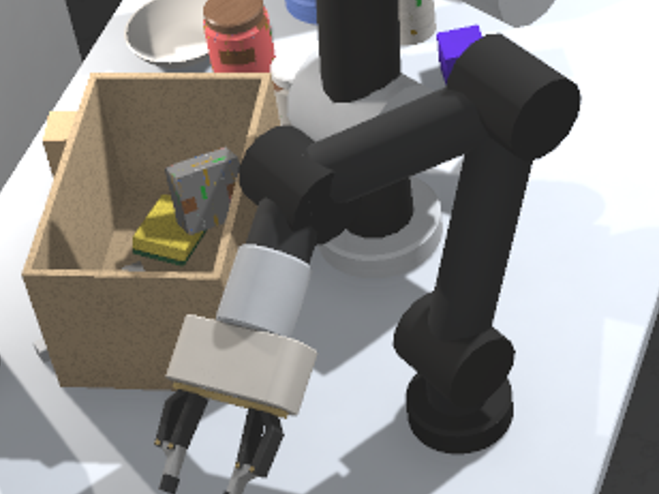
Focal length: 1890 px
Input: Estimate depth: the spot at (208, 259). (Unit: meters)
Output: 2.06
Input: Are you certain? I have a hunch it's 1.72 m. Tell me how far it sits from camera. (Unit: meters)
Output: 2.06
